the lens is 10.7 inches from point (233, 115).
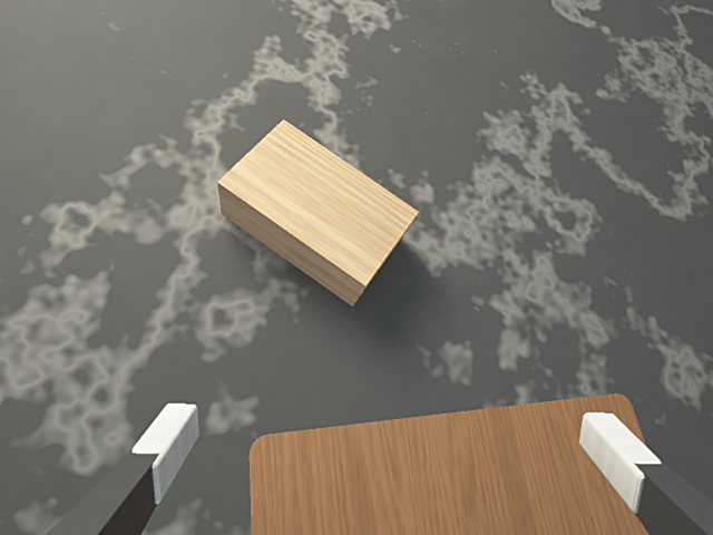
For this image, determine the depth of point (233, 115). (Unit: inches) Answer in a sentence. The z-distance from the camera to point (233, 115) is 10.7 inches.
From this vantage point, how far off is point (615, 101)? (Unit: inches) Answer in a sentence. The camera depth at point (615, 101) is 13.9 inches.
